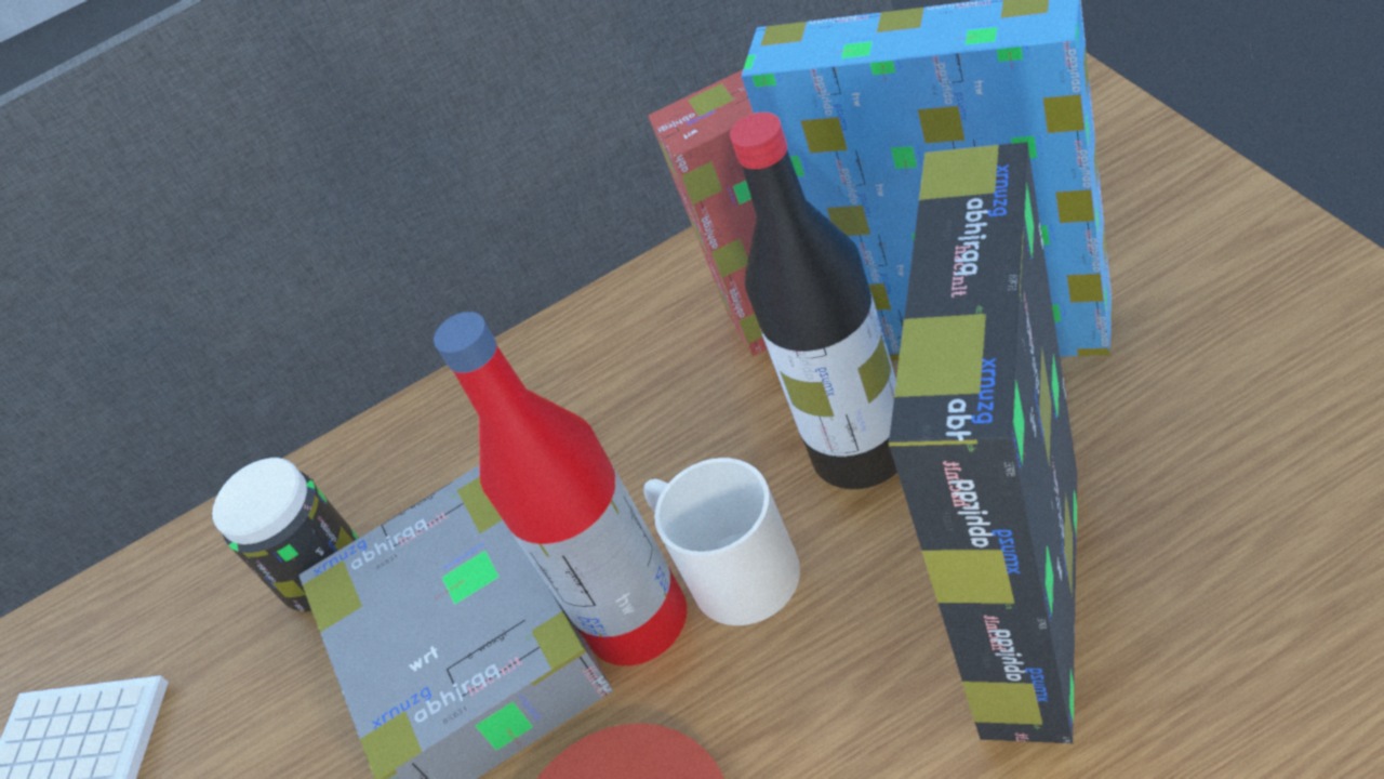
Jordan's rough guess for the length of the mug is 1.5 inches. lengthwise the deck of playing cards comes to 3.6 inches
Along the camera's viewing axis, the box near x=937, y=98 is 33 inches out.
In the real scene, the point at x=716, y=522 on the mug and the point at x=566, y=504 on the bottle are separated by 7.2 inches, point to point.
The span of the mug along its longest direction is 4.5 inches.
